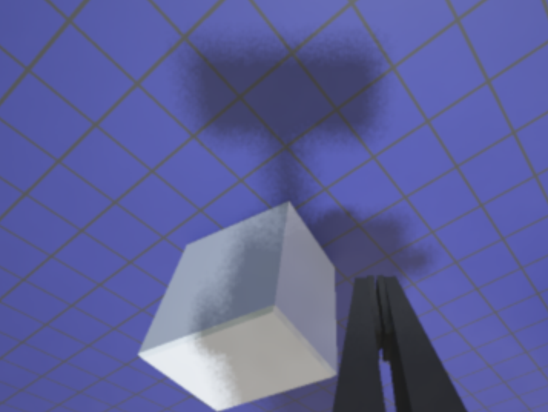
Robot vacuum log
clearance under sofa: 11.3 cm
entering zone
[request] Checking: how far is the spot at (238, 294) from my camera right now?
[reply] 14 cm
